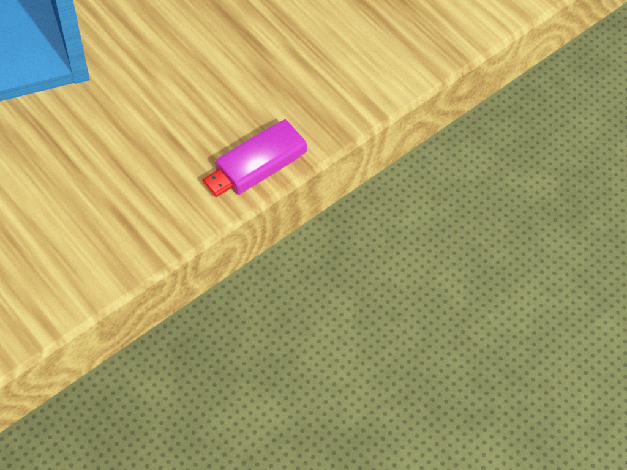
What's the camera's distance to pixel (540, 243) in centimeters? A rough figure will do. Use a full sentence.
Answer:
Seen from the camera, pixel (540, 243) lies at a depth of 138 centimetres.
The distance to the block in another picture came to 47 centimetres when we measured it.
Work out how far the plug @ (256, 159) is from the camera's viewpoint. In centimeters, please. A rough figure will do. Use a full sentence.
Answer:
The plug @ (256, 159) sits 45 centimetres from the camera.
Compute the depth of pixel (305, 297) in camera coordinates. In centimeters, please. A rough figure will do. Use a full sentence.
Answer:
The camera is separated from pixel (305, 297) by 134 centimetres.
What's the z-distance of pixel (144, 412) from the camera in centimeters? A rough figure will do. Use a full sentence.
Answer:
Relative to the camera, pixel (144, 412) sits at a depth of 128 centimetres.
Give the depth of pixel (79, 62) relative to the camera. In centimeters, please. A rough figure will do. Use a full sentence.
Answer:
The camera is separated from pixel (79, 62) by 47 centimetres.
